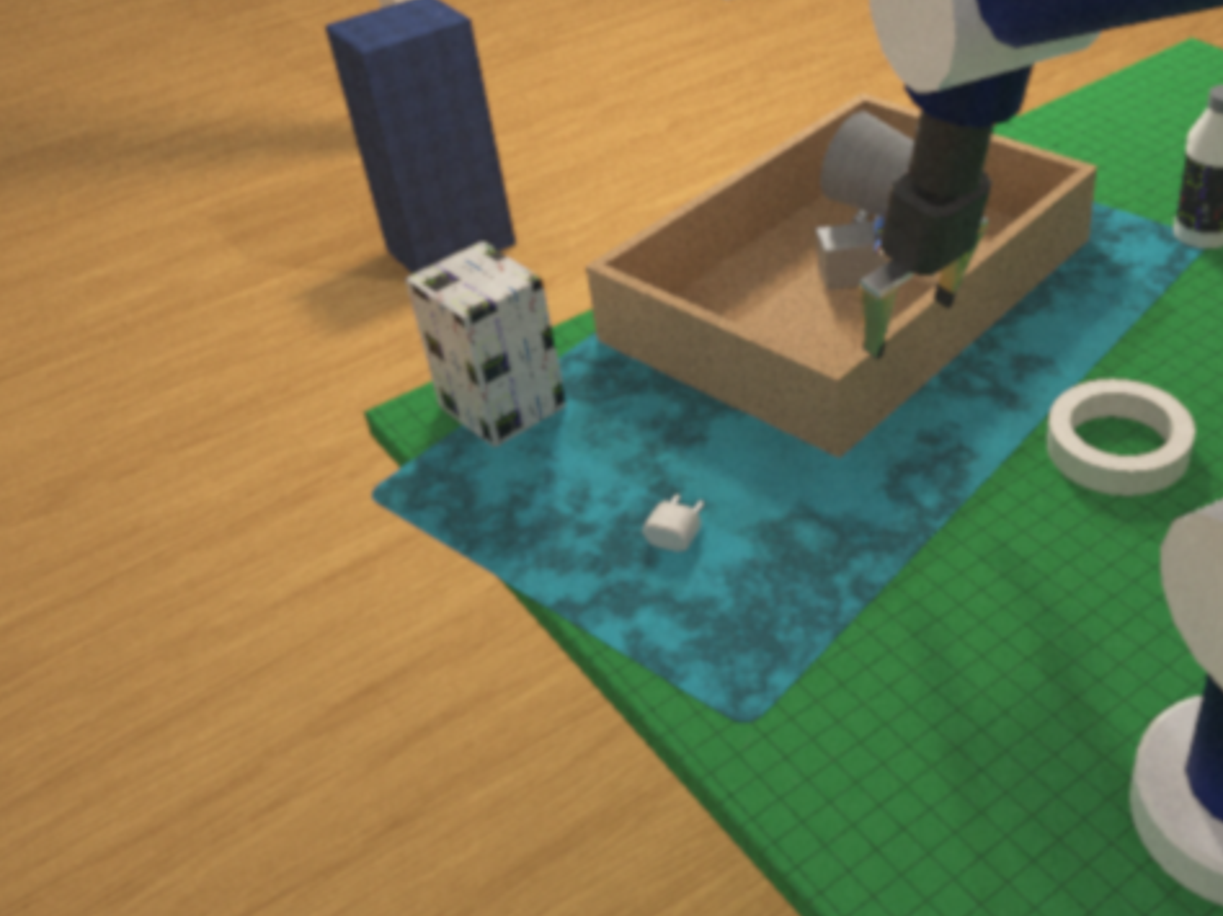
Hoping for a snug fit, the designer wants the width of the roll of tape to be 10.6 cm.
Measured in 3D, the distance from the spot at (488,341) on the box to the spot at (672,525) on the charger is 19.9 cm.
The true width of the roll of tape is 10.2 cm.
